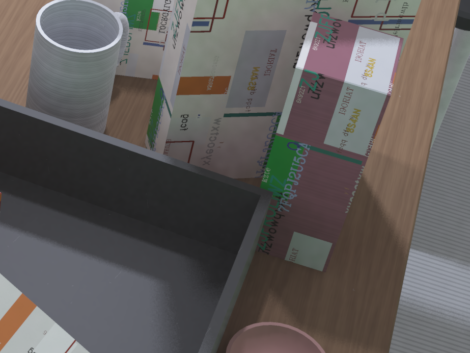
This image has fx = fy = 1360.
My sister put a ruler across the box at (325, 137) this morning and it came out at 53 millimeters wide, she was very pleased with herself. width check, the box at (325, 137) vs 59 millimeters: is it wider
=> No.
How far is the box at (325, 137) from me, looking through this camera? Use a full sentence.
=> In camera coordinates, the box at (325, 137) has a depth of 763 millimeters.
